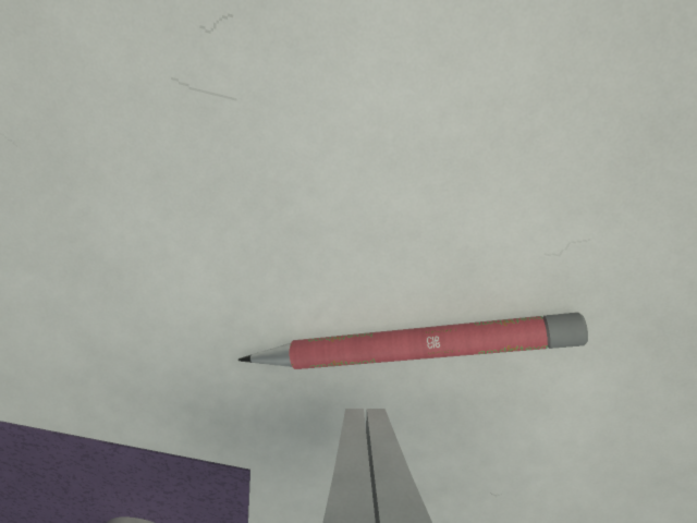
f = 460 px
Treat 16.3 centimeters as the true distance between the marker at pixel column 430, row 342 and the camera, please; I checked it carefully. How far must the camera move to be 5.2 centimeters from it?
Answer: 11.1 centimeters
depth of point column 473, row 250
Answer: Approximately 15 centimeters
